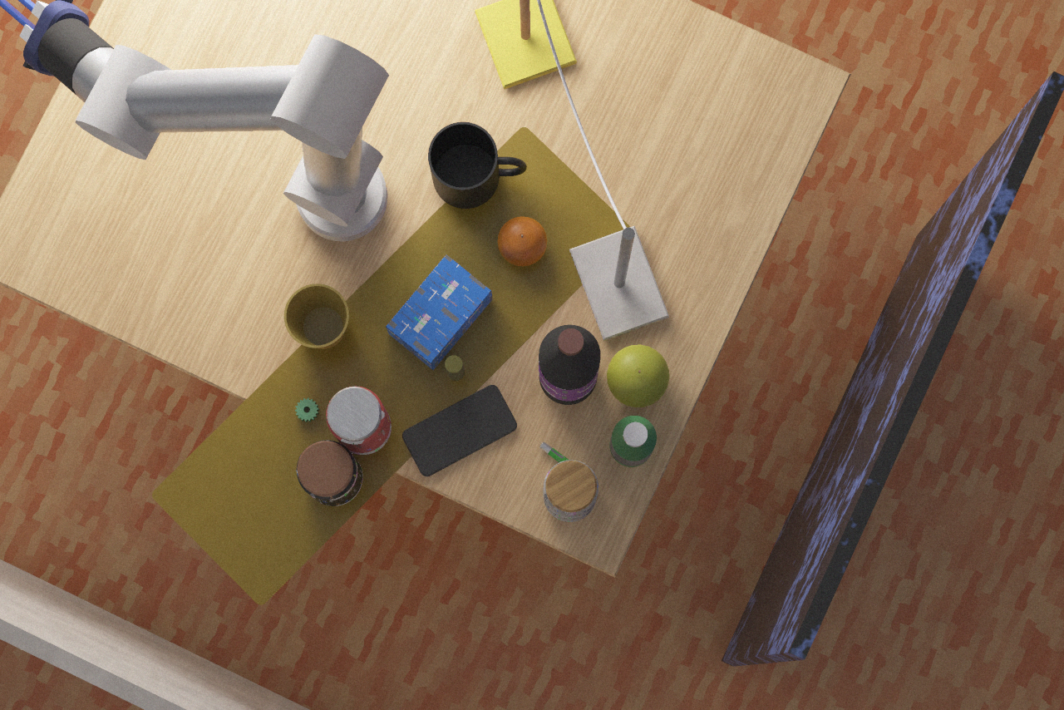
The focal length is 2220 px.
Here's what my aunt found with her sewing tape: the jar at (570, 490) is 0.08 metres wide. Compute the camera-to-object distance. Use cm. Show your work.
Physical size ~ 8.0 cm (as stated)
Edge pixels: (544, 490), (598, 490)
Apparent size = 598 - 544 = 54 px
Depth = focal length * physical size / apparent size = 2220 * 8.0 / 54 = 328.9 cm
